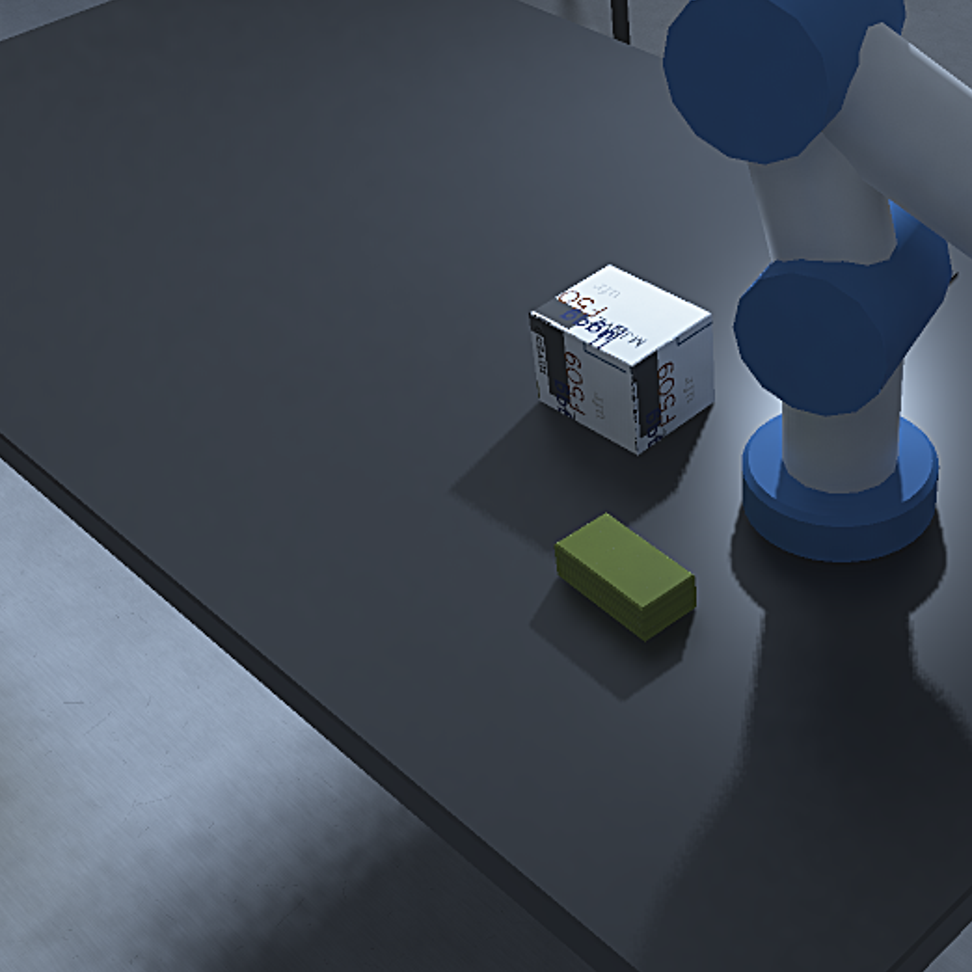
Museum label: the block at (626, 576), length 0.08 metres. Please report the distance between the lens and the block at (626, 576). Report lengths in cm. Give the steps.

Physical span ≈ 8.0 cm (from the question)
Opposite edges: (572, 535), (680, 616)
Span in pixels = √((680 - 572)² + (616 - 535)²) = 135 px
Focal length ≈ 1630 px
Distance = focal length × physical span / span in pixels = 1630 × 8.0 / 135 = 96.6 cm
